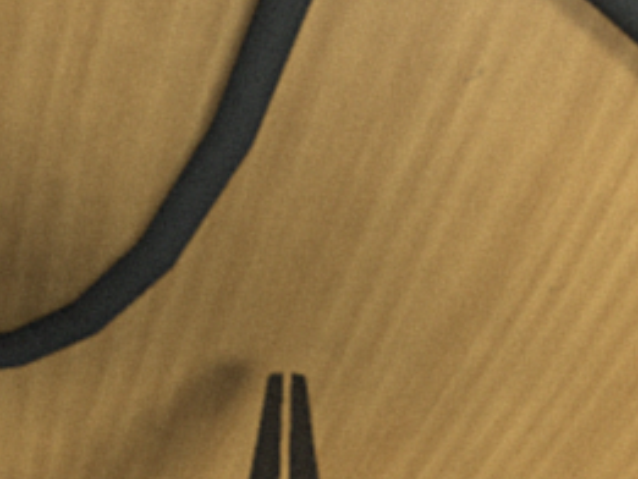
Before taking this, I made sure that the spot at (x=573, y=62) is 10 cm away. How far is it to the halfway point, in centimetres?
5 cm
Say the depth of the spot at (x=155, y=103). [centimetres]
10.3 cm
